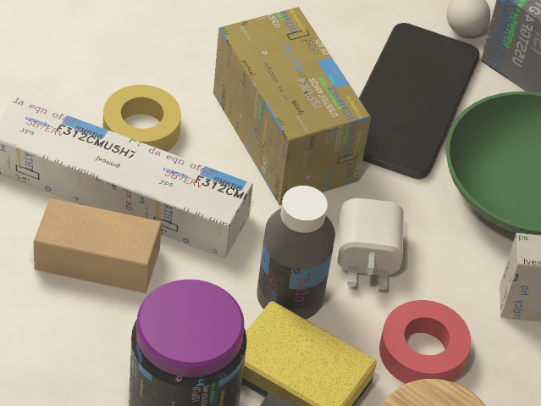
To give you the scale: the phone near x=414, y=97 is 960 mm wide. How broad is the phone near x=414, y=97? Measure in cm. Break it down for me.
960 mm can't be right, so I'll go by the picture.
Depth ≈ 130.3 cm
Edges: (368, 81), (452, 118)
Span in pixels = √((452 − 368)² + (118 − 81)²) = 92 px
Focal length ≈ 1660 px
True span = depth × span in pixels ÷ focal length = 130.3 × 92 ÷ 1660 = 7.2 cm
